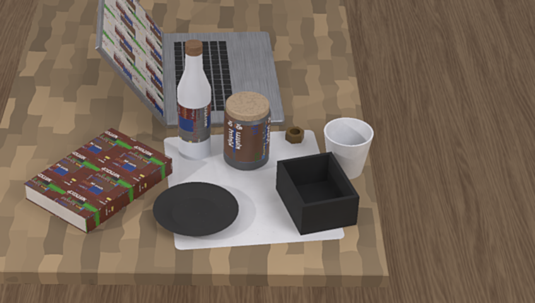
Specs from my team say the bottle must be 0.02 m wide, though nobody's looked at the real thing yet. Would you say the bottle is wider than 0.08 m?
no
